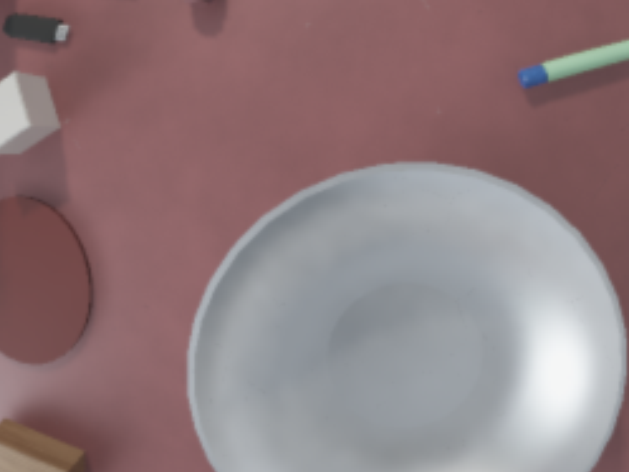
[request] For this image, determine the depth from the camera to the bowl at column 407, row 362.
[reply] Its depth is about 25.5cm.
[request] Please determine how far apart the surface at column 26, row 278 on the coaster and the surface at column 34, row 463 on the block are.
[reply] Around 10.7cm, point to point.
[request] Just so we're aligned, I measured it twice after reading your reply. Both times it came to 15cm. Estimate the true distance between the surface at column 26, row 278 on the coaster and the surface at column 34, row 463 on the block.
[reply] Using the given value, 15cm.
